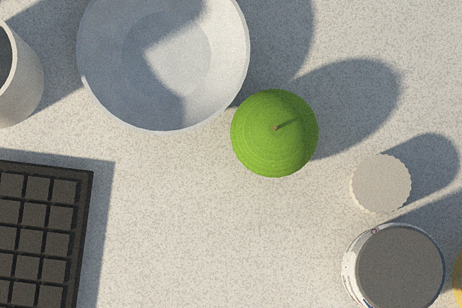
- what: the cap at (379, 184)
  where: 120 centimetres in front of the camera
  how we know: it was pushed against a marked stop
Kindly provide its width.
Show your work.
Distance from the camera ≈ 120.0 cm (your figure)
Opposite edges: (355, 202), (405, 166)
Size in pixels = √((405 − 355)² + (202 − 166)²) = 62 px
Focal length ≈ 1310 px
Real size = distance from the camera × size in pixels / focal length = 120.0 × 62 / 1310 = 5.7 cm
